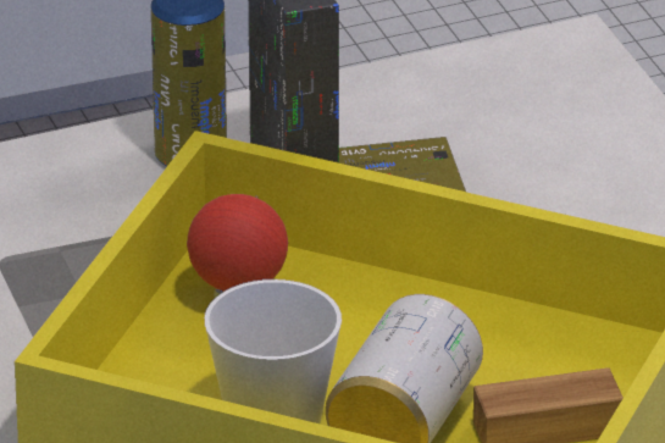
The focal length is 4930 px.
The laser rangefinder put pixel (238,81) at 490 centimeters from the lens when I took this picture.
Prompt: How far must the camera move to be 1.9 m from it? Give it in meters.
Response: That would be 3 m.

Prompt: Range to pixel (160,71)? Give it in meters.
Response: The camera is 3.54 m from pixel (160,71).

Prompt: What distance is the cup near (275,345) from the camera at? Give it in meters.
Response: It's 3.34 m away.

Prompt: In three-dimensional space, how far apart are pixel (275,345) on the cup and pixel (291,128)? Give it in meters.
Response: 0.19 m

